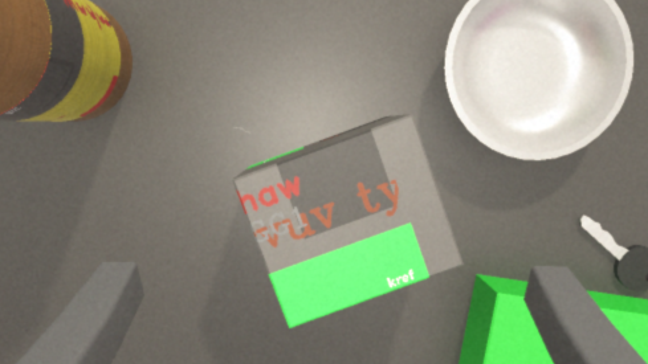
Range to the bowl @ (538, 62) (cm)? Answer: 23 cm.
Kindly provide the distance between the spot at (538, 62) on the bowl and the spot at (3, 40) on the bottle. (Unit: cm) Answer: 21 cm.
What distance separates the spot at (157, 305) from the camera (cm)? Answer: 24 cm.
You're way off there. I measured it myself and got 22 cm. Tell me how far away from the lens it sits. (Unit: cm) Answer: 22 cm.
